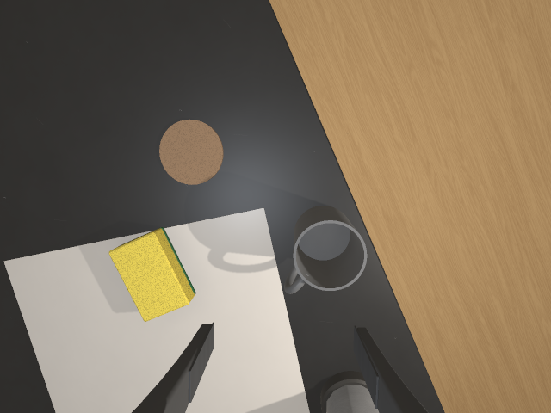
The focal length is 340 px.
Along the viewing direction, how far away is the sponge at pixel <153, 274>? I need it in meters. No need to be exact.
0.45m
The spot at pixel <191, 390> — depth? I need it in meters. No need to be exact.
0.12m
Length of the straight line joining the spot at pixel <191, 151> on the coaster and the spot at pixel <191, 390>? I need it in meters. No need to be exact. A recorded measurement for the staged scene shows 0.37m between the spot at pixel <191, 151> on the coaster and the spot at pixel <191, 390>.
0.37m
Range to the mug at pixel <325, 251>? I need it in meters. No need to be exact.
0.46m
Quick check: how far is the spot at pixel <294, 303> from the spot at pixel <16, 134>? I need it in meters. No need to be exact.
0.45m
